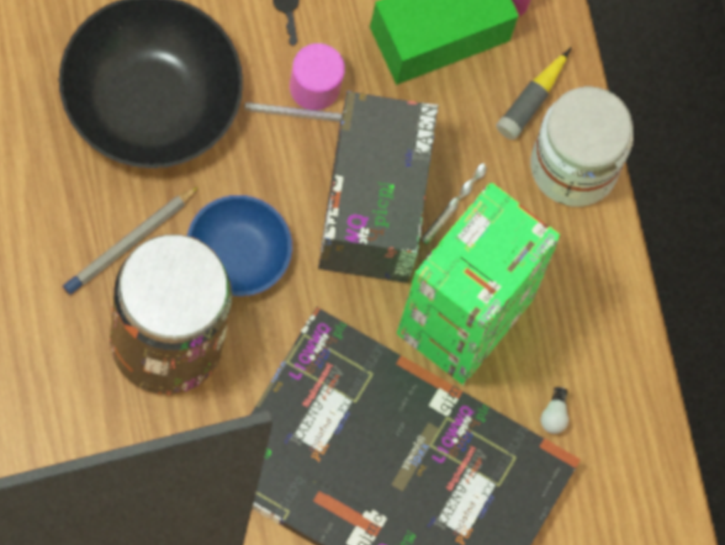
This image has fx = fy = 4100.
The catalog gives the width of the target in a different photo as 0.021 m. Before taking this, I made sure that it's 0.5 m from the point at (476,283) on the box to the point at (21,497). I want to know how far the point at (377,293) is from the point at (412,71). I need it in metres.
0.2 m

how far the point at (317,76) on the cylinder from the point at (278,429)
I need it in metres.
0.3 m

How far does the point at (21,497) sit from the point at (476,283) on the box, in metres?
0.5 m

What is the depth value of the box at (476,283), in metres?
2.9 m

